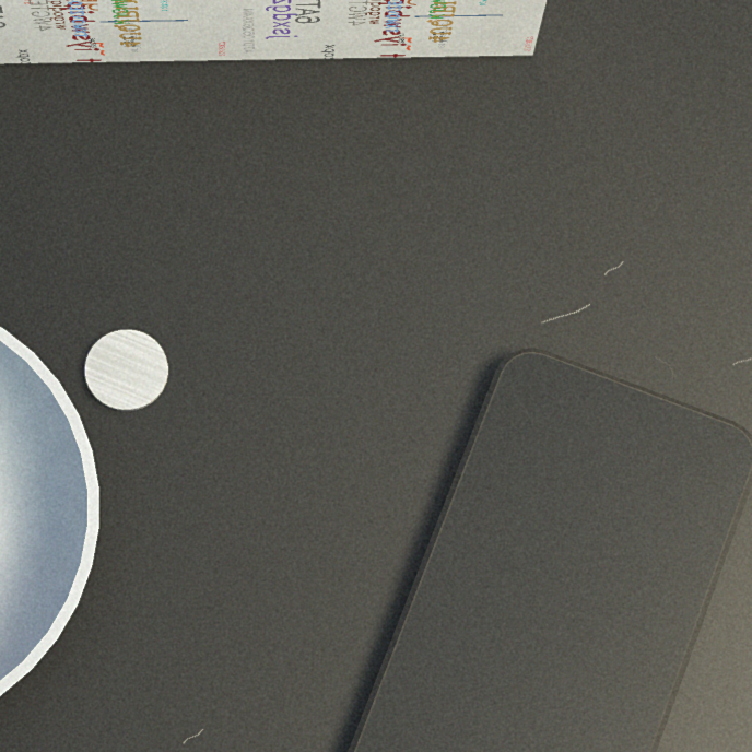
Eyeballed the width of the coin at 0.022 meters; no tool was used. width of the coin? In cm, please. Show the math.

Depth ≈ 73.1 cm
Edge pixels: (84, 369), (167, 369)
Apparent span = 167 - 84 = 83 px
Focal length ≈ 2700 px
Actual span = depth * apparent span / focal length = 73.1 * 83 / 2700 = 2.2 cm
